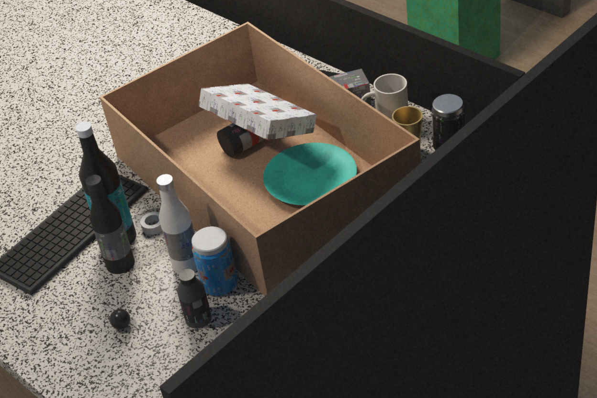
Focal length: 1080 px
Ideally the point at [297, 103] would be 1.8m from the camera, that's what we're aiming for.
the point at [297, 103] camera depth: 2.51m
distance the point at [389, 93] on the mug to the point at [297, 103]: 0.24m
